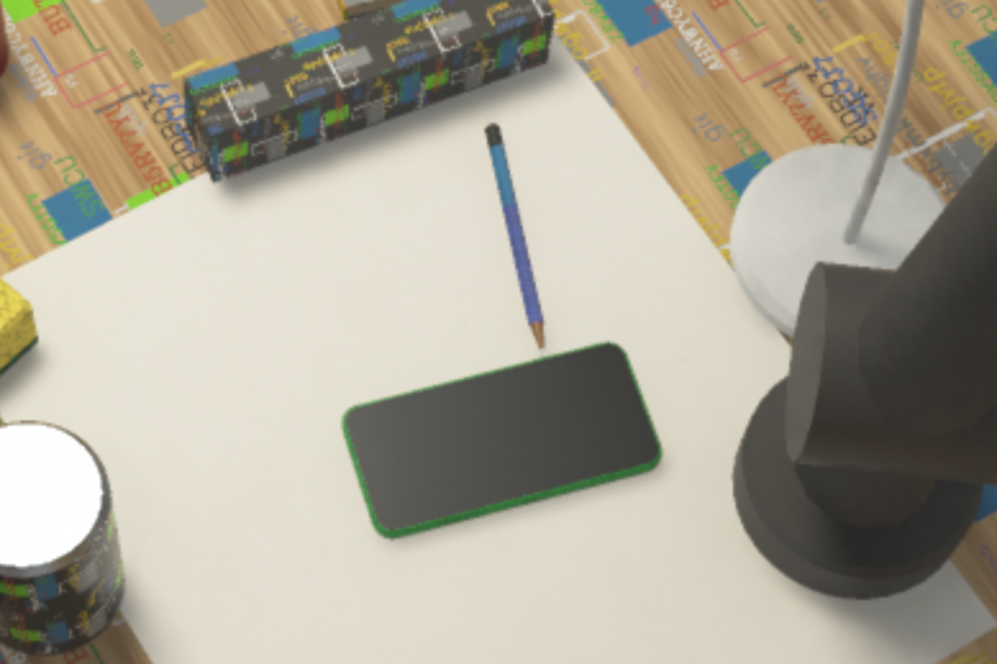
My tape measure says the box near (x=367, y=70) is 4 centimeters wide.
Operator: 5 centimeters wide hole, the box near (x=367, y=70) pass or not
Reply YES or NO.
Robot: YES.
